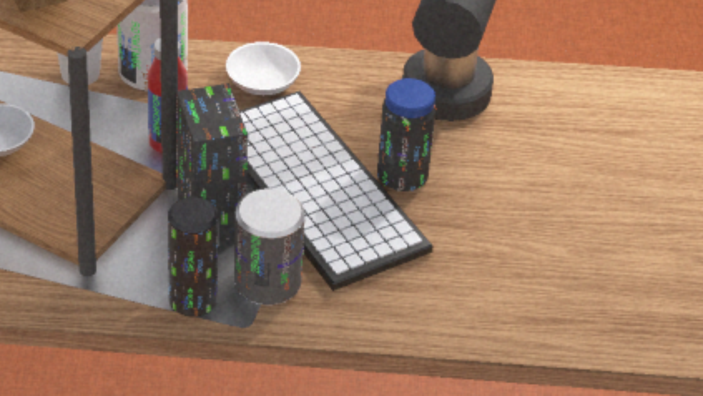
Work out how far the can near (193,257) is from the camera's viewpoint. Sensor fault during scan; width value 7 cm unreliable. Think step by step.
Real size ≈ 5.1 cm
Edge pixels: (168, 257), (216, 257)
Apparent size = 216 − 168 = 48 px
Focal length ≈ 1800 px
Depth = focal length × real size / apparent size = 1800 × 5.1 / 48 = 191.2 cm
